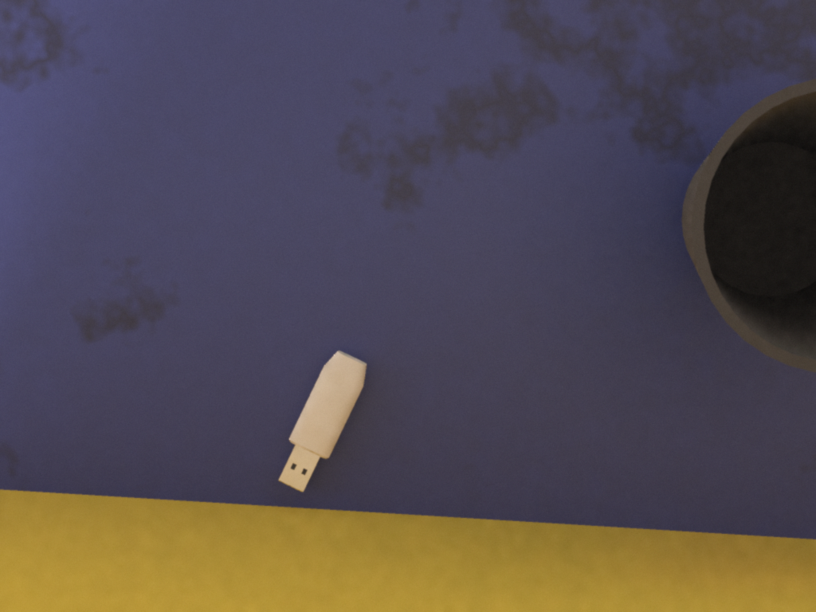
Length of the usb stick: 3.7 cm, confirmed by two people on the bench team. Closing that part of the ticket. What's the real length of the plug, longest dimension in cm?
The true length of the plug, not its pixel size, is 4.2 cm.
